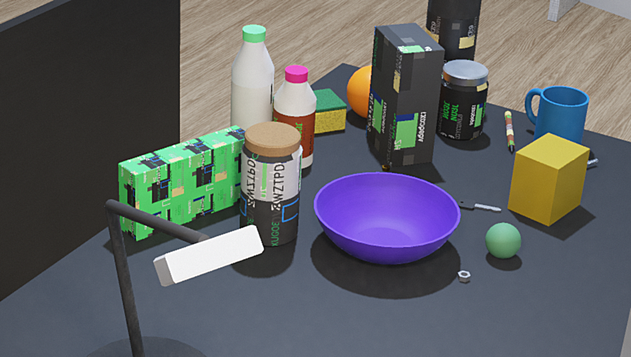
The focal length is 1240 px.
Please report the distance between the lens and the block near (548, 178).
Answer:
About 1.53 m.
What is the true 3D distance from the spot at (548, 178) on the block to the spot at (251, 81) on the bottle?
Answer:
About 0.4 m.
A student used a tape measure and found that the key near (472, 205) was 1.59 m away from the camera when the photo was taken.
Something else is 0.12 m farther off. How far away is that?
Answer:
1.71 m.
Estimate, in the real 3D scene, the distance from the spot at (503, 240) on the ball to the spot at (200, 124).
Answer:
About 2 m.
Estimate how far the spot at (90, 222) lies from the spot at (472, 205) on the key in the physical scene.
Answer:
About 0.74 m.
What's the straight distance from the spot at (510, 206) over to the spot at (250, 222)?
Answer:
About 0.35 m.
